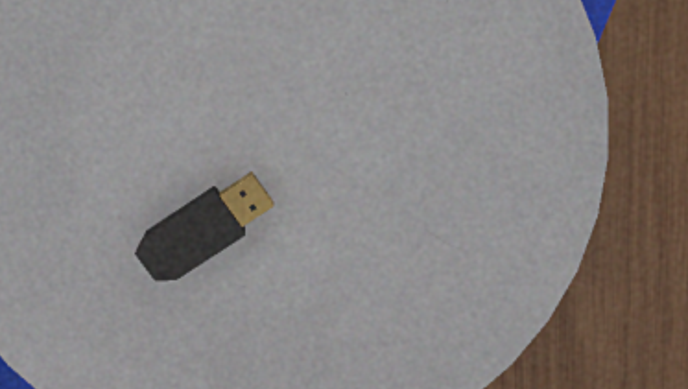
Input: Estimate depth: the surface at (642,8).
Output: 27.6 cm
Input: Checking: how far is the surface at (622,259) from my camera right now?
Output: 29.8 cm
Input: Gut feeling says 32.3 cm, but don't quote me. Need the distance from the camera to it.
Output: 29.8 cm
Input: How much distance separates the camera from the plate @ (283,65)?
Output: 26.2 cm
